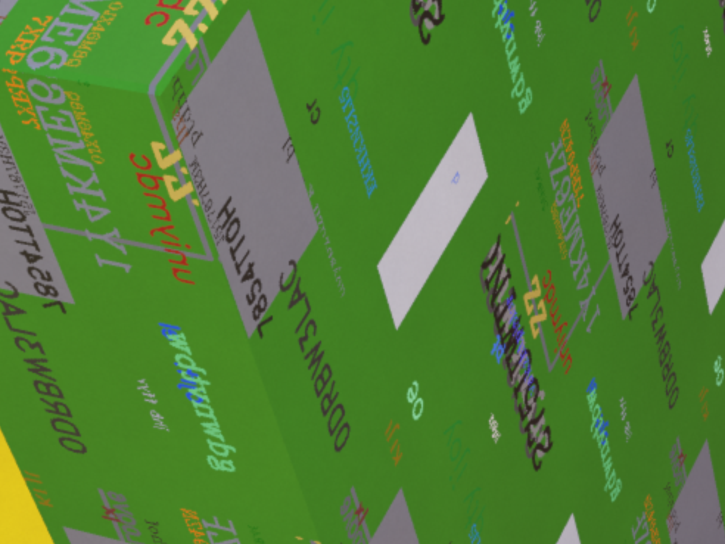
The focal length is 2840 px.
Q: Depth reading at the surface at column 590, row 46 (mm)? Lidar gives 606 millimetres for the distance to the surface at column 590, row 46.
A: 606 millimetres.
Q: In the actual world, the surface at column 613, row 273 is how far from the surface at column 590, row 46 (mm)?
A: 60 millimetres.
